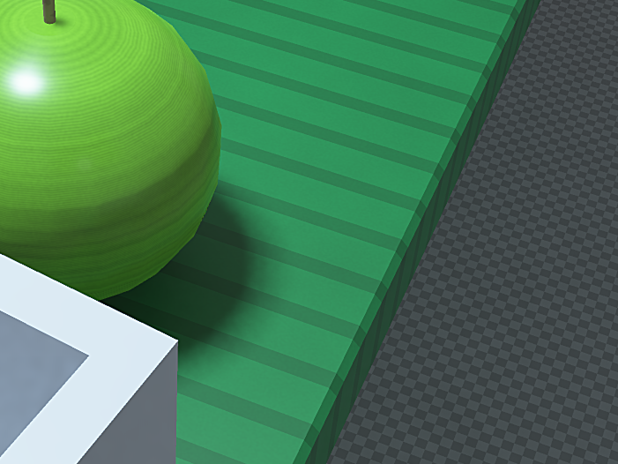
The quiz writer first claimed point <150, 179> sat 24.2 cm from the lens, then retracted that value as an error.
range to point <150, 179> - 26.7 cm
